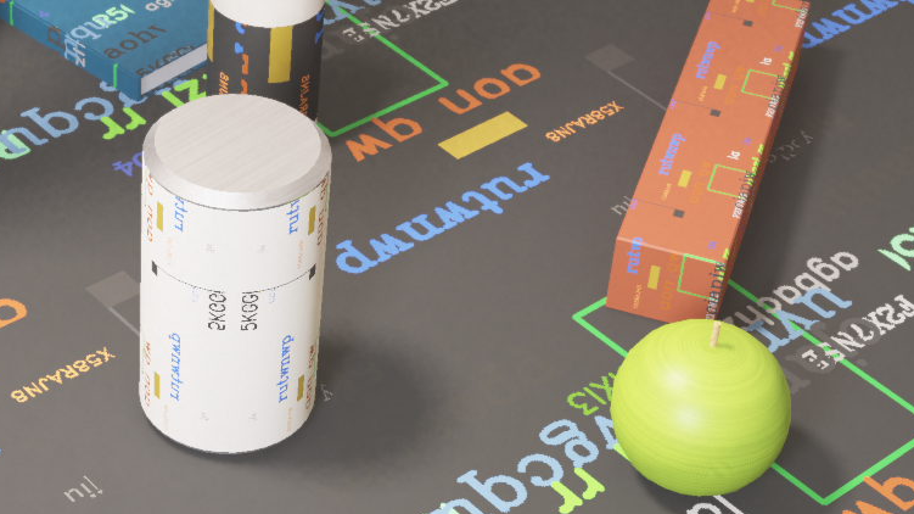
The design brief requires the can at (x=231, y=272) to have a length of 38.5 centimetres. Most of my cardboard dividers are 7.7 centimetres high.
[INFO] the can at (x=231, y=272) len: 13.3 centimetres
